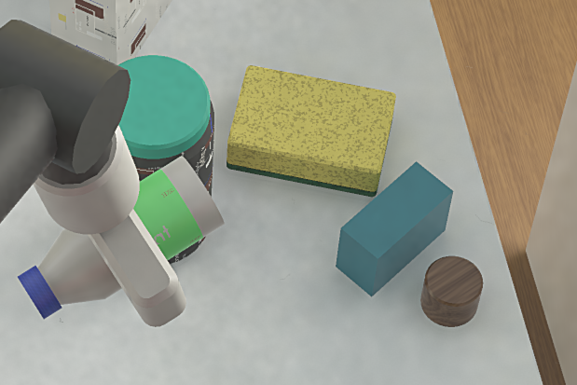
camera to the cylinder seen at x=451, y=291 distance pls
60.1 in

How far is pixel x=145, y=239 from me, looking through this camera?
48.8 in

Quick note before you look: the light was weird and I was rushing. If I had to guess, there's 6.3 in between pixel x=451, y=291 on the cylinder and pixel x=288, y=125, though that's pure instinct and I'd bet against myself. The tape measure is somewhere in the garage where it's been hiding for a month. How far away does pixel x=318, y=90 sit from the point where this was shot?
63.2 in

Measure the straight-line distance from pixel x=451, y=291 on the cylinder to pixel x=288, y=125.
6.7 in

